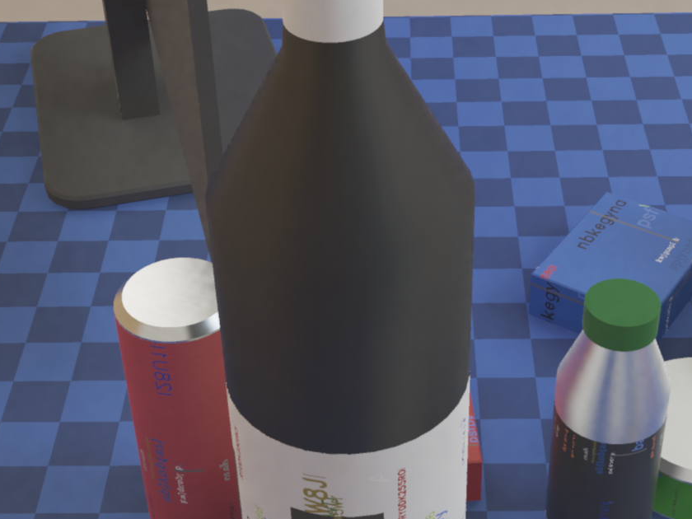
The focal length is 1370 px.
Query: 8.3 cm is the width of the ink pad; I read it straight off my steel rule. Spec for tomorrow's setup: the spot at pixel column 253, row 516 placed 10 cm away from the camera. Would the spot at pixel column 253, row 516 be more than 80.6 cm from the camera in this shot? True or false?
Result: False.
